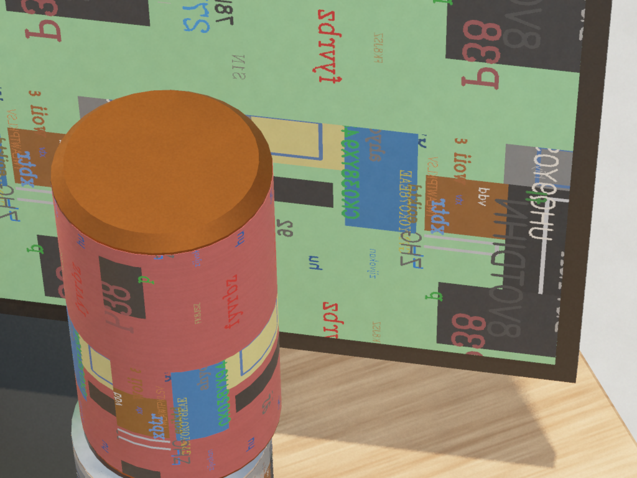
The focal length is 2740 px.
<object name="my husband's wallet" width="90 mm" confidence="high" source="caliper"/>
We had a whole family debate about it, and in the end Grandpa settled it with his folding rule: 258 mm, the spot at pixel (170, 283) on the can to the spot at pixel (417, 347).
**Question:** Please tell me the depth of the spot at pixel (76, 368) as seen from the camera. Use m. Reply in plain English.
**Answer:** The depth is 0.698 m.

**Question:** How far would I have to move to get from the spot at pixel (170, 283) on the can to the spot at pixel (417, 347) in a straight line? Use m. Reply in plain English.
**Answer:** 0.258 m, going by the figure you gave.

